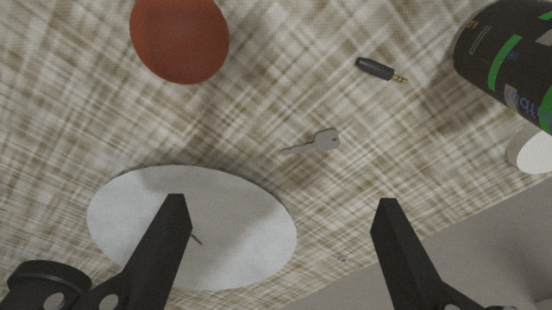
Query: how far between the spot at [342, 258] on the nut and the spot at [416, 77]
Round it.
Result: about 0.23 m
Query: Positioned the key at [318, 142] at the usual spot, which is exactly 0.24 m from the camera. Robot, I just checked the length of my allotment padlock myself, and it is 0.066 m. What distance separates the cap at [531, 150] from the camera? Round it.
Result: about 0.24 m
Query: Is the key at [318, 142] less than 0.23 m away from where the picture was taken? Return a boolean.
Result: false
